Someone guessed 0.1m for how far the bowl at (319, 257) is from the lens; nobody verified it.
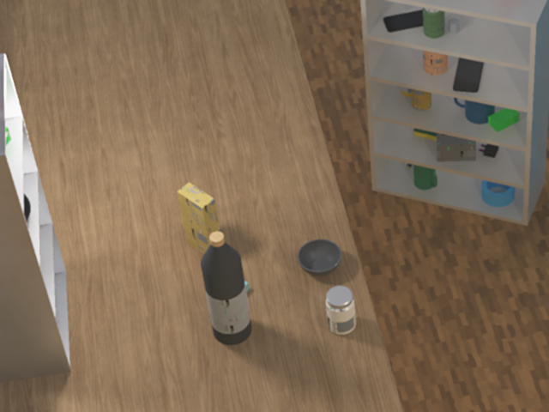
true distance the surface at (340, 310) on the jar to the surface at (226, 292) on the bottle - 0.26m
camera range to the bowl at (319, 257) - 3.54m
